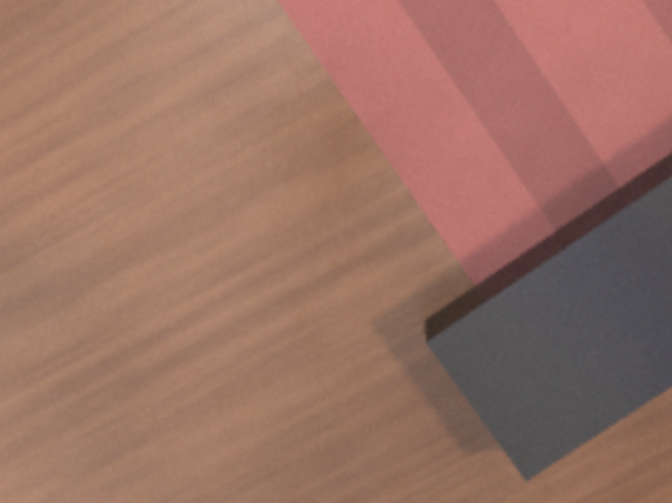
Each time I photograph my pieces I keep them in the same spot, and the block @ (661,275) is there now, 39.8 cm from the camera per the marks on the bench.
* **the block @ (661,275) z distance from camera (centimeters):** 39.8
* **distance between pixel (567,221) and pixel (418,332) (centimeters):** 6.5
